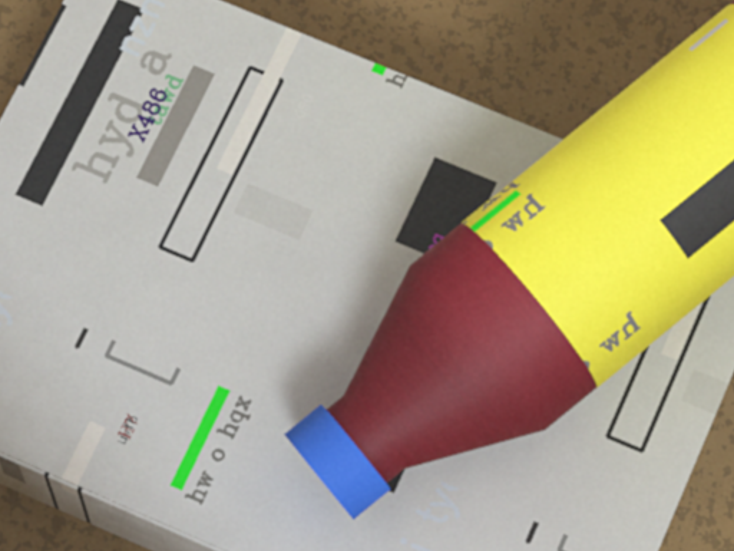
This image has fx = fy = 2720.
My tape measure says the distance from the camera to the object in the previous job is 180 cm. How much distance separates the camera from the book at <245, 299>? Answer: The scene depth at the book at <245, 299> is 77.6 cm.
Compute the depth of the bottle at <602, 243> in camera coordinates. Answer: The distance from the camera to the bottle at <602, 243> is 71.5 cm.
